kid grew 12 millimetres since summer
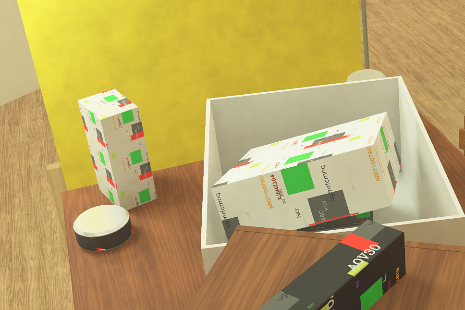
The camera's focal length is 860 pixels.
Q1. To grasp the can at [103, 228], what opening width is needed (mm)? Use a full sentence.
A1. The span of the can at [103, 228] from edge to edge is 82 millimetres.

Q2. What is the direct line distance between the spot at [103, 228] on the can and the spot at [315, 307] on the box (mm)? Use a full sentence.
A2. As the crow flies, the spot at [103, 228] on the can to the spot at [315, 307] on the box is 692 millimetres.

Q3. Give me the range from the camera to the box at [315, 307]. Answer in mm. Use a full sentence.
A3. The camera sees the box at [315, 307] at a depth of 646 millimetres.

